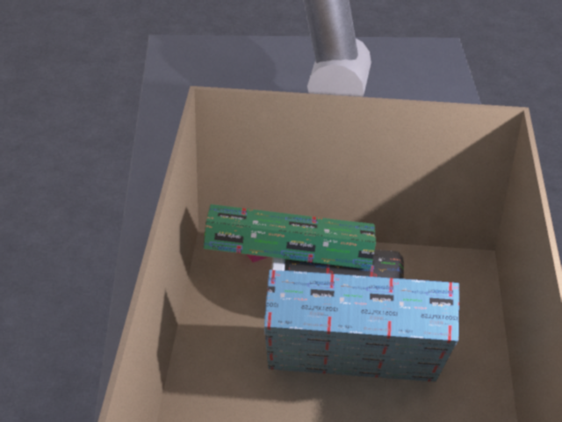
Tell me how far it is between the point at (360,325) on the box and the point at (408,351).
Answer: 2.9 in
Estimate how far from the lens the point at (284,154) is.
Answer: 50.1 in
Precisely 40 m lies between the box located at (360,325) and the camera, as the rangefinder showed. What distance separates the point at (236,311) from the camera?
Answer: 48.9 in
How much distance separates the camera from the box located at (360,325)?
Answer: I think there's been a mix-up: it looks like 39.9 in, not 40 m.
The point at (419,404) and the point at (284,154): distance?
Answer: 13.7 in
